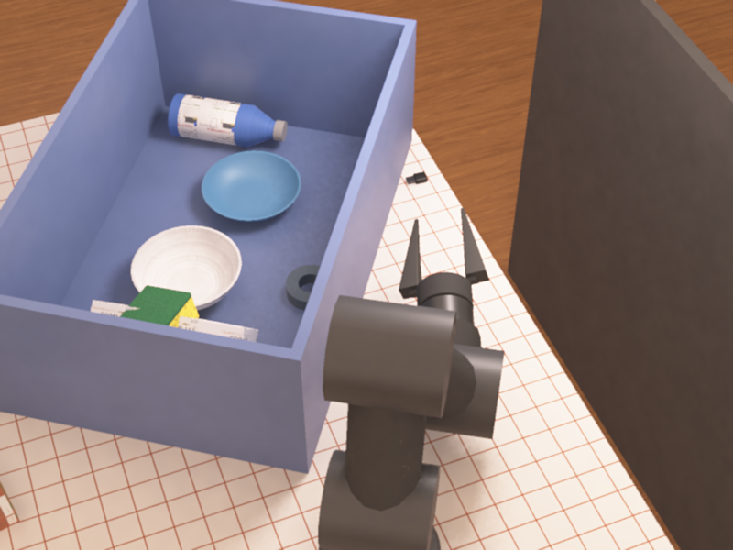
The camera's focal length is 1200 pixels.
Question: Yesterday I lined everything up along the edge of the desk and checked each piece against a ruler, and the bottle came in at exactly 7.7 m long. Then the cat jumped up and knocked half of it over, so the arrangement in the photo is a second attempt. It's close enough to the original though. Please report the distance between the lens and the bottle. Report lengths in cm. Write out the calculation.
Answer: 7.7 m can't be right, so I'll go by the picture.
True span ≈ 17.6 cm
Endpoints: (168, 113), (286, 131)
Span in pixels = √((286 - 168)² + (131 - 113)²) = 119 px
Distance from the camera = focal length × true span / span in pixels = 1200 × 17.6 / 119 = 177.5 cm
